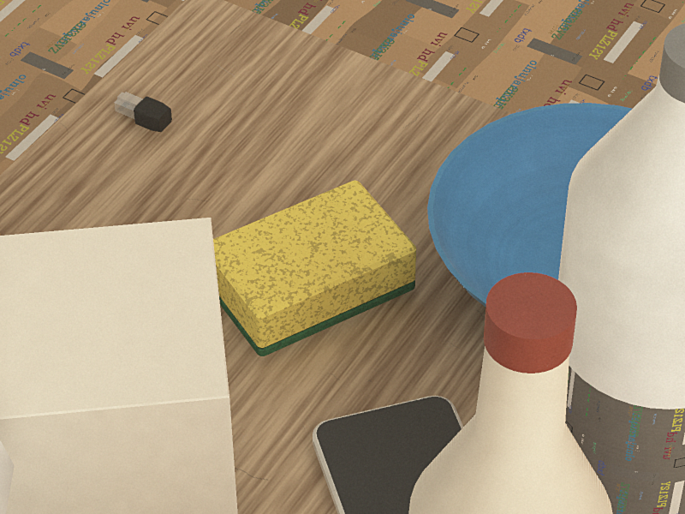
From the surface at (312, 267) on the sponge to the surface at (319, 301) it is 0.02 m.
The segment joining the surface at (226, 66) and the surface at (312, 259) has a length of 0.21 m.
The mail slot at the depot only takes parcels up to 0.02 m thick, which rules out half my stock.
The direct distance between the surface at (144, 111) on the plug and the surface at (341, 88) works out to 0.12 m.
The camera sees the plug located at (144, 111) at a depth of 1.14 m.
